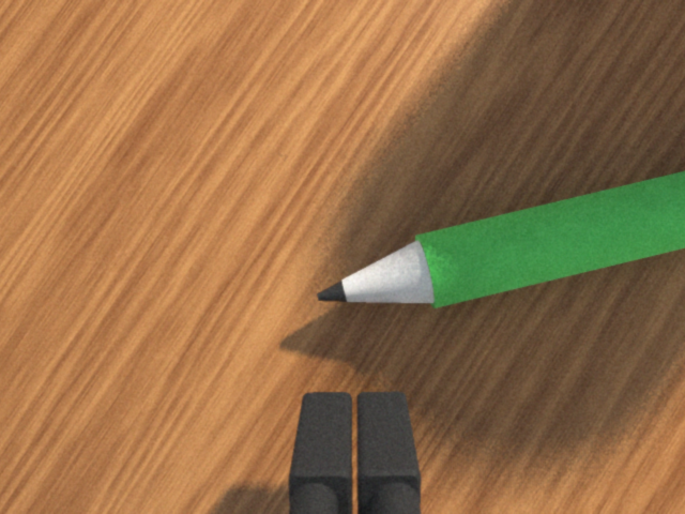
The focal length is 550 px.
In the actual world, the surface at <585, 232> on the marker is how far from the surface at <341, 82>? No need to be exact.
0.06 m
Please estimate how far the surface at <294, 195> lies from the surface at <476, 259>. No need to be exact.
0.04 m
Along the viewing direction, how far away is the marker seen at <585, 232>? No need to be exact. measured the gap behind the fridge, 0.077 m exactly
0.09 m
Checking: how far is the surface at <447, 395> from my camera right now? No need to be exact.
0.11 m
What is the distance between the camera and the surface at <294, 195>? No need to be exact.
0.11 m
